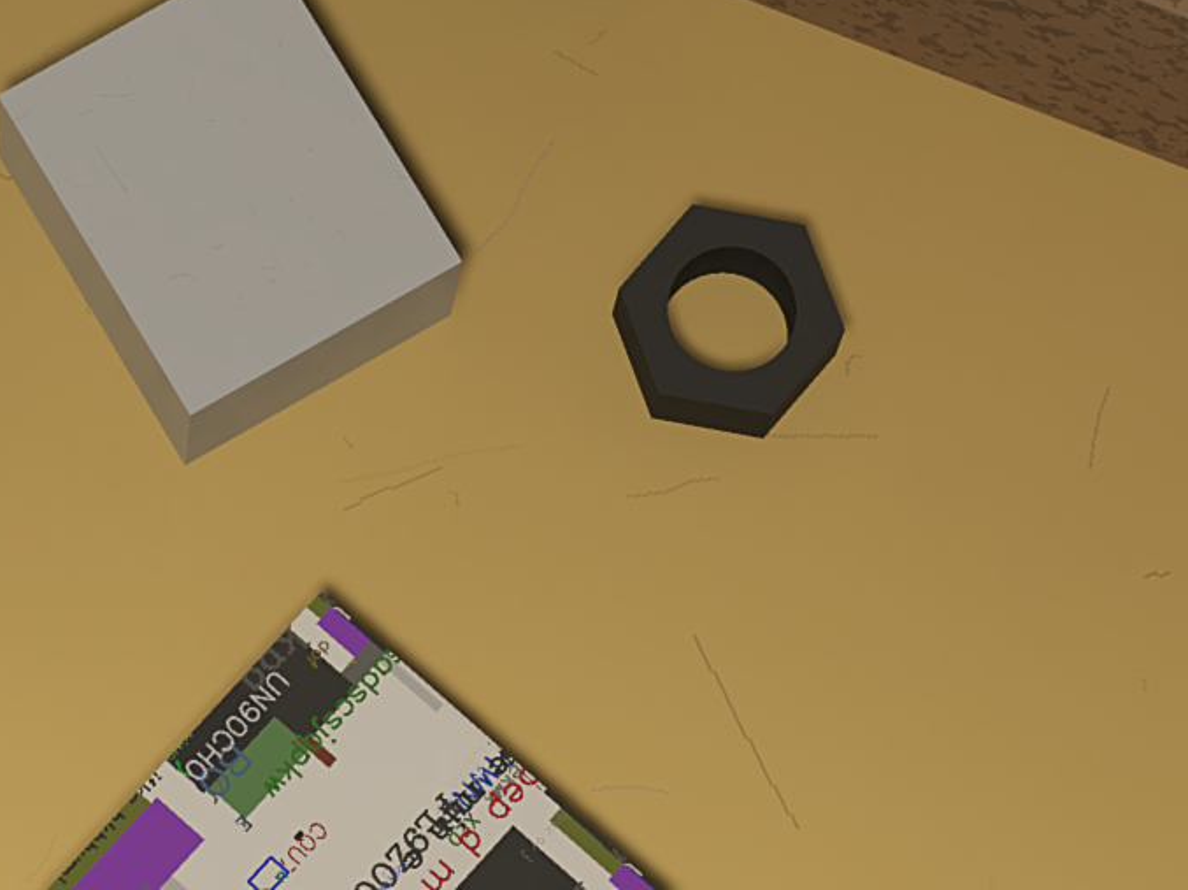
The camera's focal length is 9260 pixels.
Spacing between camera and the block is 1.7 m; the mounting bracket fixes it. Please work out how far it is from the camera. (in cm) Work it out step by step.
Distance = 170.0 cm (as stated)
There's nothing to calculate: the depth is 170.0 cm.
